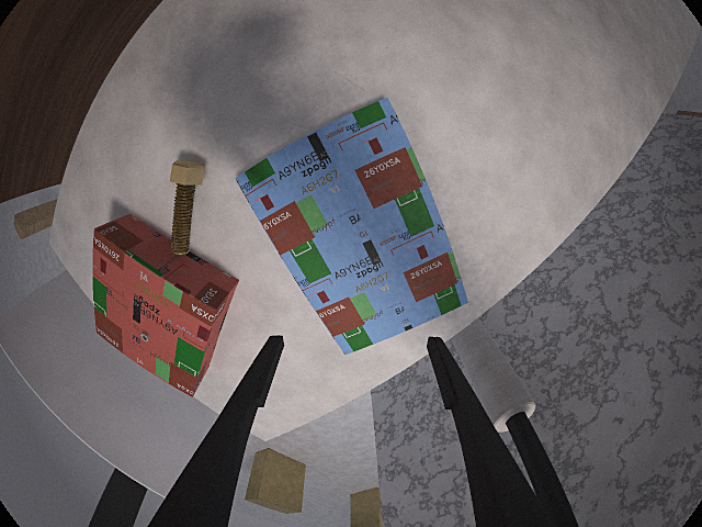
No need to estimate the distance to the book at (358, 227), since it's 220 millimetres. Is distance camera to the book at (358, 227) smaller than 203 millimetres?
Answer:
No
